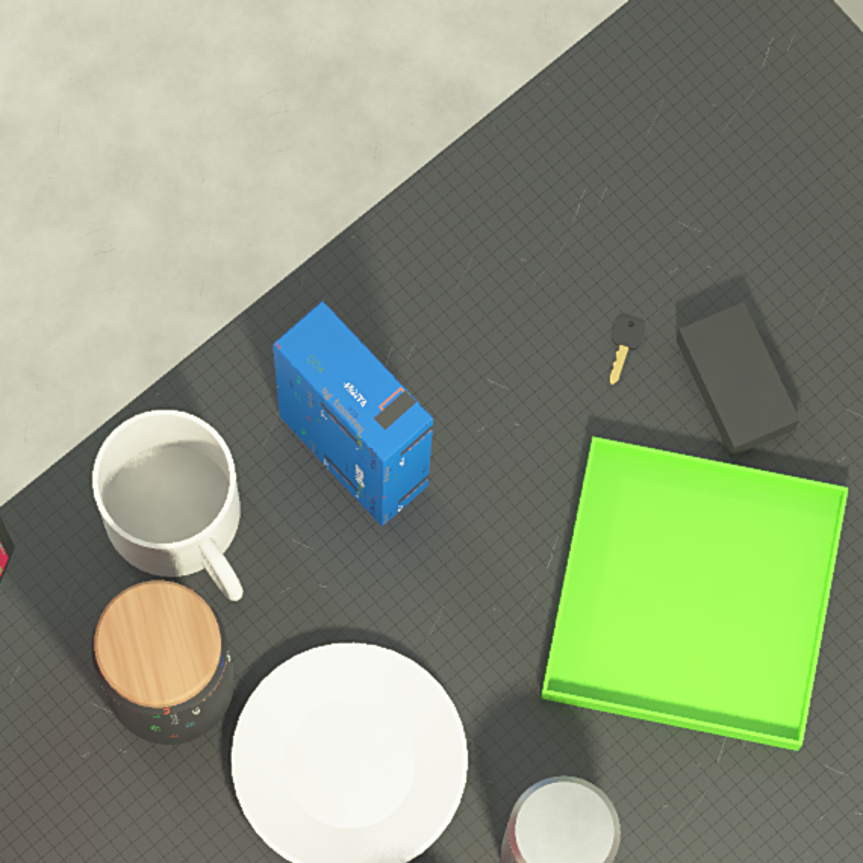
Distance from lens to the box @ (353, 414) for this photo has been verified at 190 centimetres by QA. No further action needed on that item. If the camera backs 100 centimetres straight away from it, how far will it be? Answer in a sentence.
It works out to 290 centimetres.
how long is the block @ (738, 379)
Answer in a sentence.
The overall length of the block @ (738, 379) works out to 8 centimetres.
